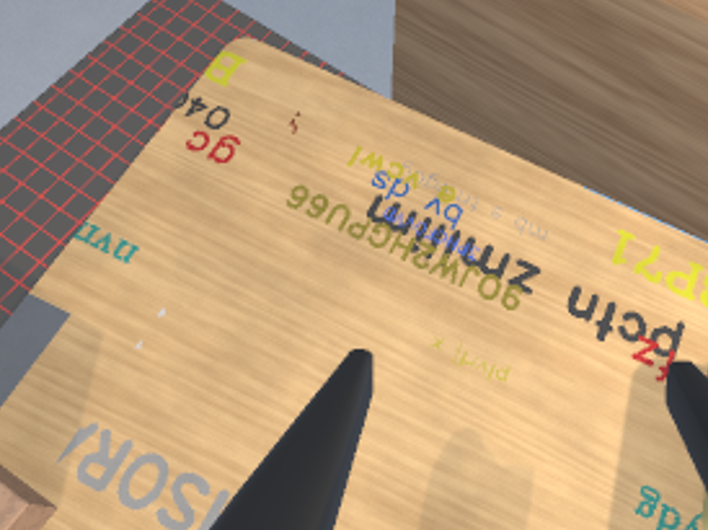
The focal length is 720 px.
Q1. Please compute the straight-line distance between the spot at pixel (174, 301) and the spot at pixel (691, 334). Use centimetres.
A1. 29.3 cm

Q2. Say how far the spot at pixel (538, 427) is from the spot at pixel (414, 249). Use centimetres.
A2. 12.2 cm

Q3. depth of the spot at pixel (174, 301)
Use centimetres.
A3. 41.9 cm

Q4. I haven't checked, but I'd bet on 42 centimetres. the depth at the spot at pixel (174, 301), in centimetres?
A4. 41.9 cm

